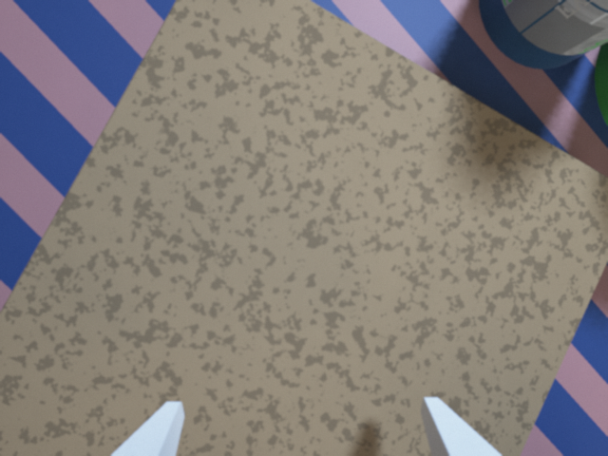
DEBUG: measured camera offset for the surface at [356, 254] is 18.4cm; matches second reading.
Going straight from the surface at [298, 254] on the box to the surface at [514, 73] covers 17.5cm.
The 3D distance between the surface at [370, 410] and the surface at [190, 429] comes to 8.4cm.
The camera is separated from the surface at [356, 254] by 18.4cm.
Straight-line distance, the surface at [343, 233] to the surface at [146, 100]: 10.8cm.
